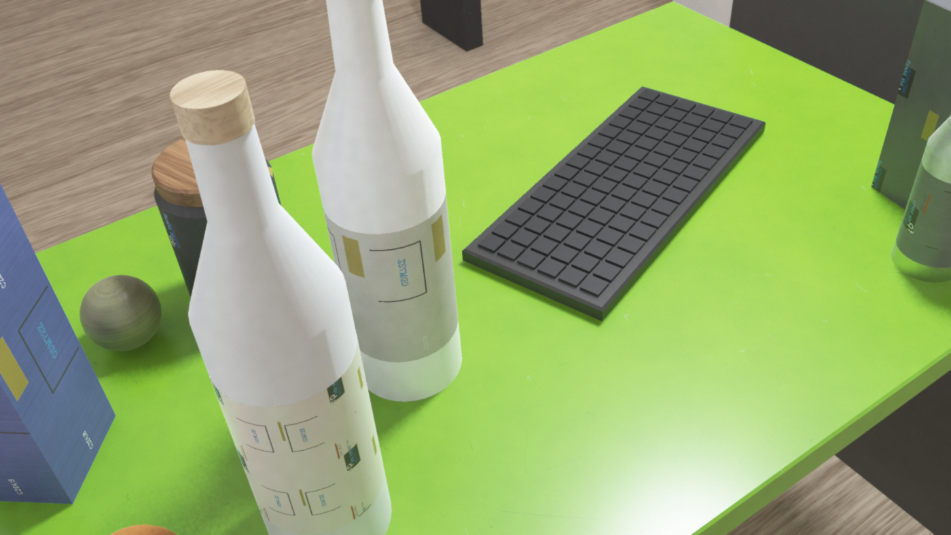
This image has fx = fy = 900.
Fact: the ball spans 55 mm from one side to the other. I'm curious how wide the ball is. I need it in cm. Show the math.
Actual span ≈ 5.5 cm (your figure)
So the width is 5.5 cm.
